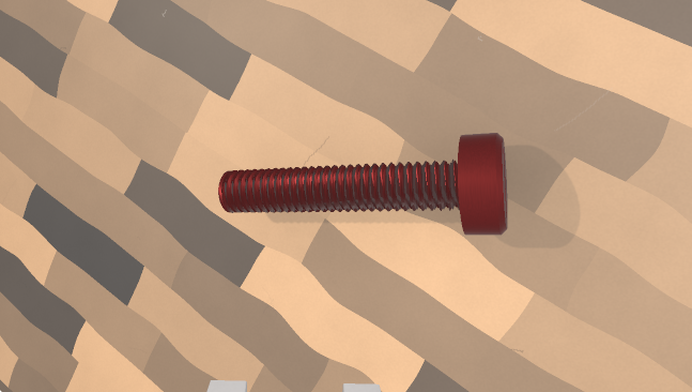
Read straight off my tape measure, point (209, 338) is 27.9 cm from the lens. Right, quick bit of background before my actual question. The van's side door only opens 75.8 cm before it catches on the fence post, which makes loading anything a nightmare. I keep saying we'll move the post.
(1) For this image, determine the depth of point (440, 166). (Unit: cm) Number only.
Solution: 21.2
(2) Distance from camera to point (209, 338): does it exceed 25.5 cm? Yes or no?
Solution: yes
